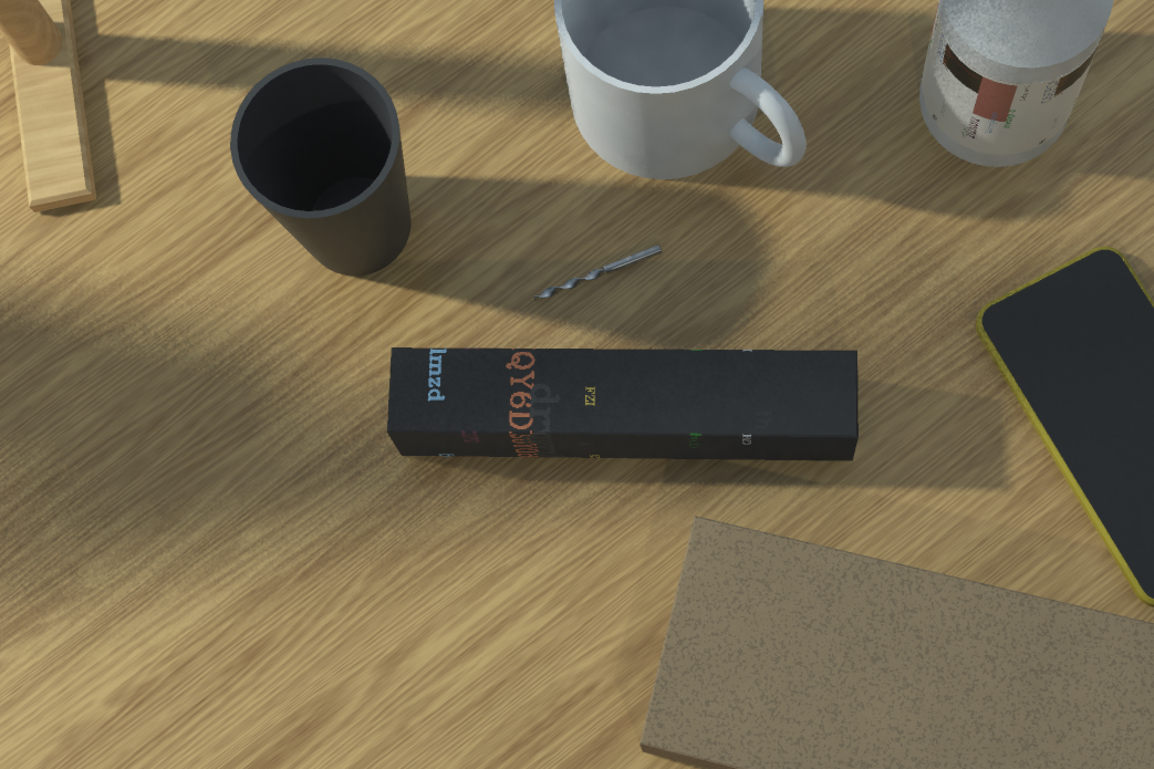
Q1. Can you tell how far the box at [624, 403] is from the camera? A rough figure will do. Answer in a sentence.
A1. The camera sees the box at [624, 403] at a depth of 90 cm.

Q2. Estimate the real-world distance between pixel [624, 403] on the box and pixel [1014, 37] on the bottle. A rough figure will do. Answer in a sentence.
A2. The direct distance between pixel [624, 403] on the box and pixel [1014, 37] on the bottle works out to 22 cm.

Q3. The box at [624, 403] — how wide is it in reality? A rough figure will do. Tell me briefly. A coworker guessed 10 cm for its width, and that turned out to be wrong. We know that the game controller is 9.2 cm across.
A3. The box at [624, 403] has a width of 5 cm.

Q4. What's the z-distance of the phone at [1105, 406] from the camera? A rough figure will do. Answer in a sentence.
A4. Relative to the camera, the phone at [1105, 406] sits at a depth of 92 cm.

